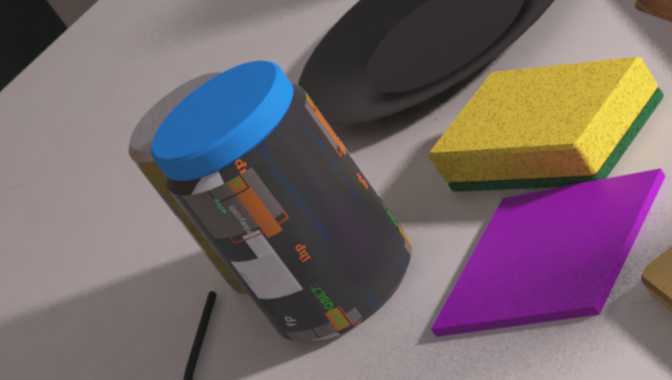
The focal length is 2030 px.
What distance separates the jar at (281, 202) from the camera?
101.7 centimeters.
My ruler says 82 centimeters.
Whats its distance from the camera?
The answer is 82 centimeters.
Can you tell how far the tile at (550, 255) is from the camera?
The camera is 80.4 centimeters from the tile at (550, 255).
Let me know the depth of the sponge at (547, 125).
84.8 centimeters from the camera.
